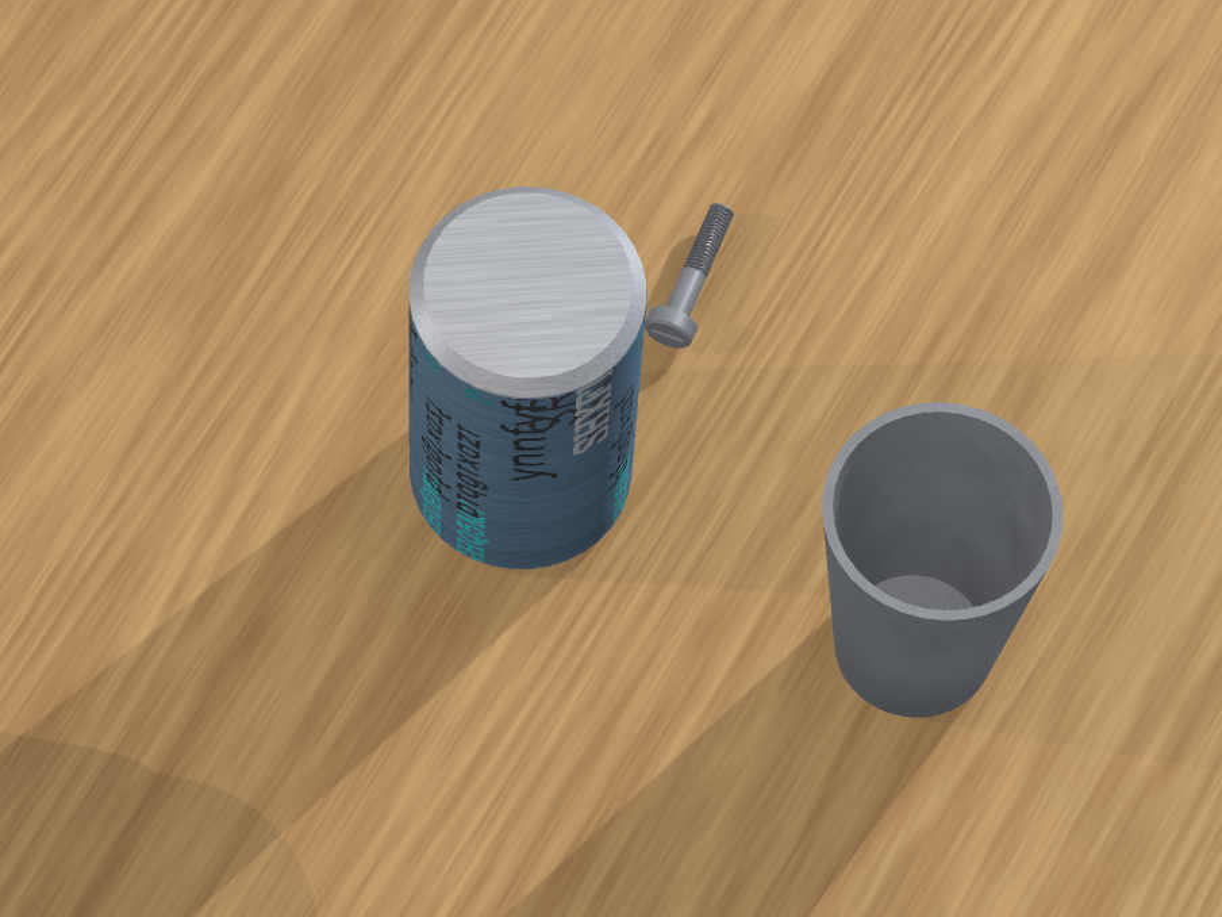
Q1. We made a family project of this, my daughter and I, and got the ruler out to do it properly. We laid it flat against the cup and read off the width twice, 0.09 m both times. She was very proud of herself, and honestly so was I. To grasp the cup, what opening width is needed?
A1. 0.09 m

